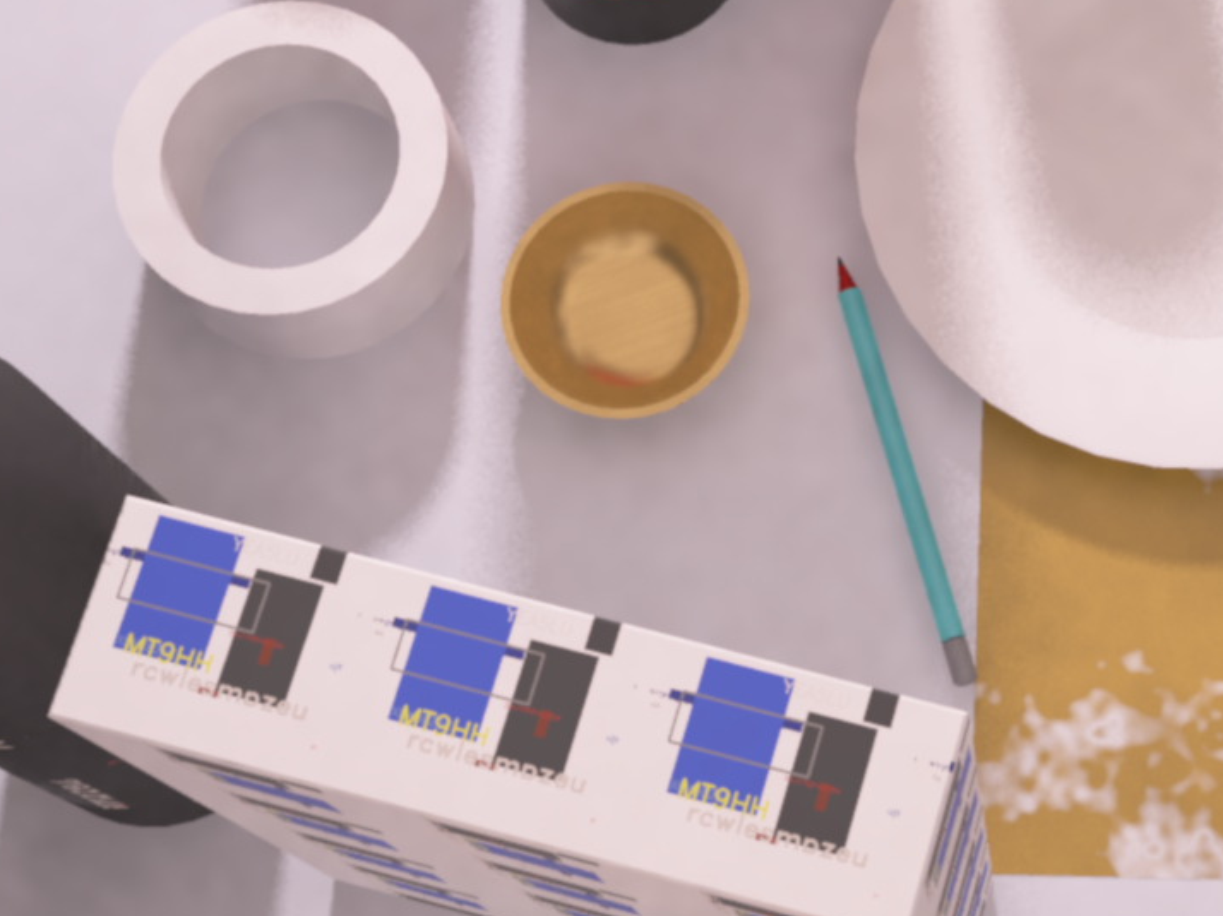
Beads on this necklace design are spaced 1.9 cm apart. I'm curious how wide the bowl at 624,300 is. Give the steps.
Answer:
Depth ≈ 97.8 cm
Endpoints: (501, 300), (747, 300)
Span in pixels = 747 - 501 = 246 px
Focal length ≈ 3050 px
True span = depth × span in pixels / focal length = 97.8 × 246 / 3050 = 7.9 cm
